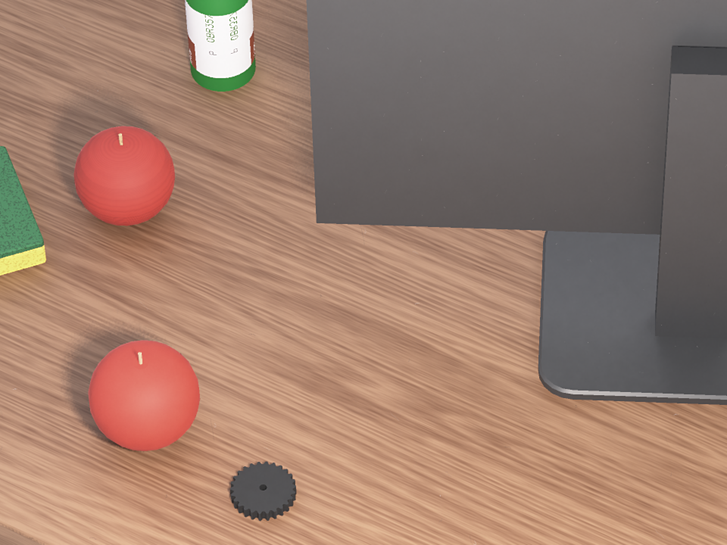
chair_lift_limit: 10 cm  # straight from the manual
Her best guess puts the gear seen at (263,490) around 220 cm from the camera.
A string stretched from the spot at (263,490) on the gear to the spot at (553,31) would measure 38 cm.
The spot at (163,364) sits 252 cm from the camera.
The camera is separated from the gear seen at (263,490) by 252 cm.
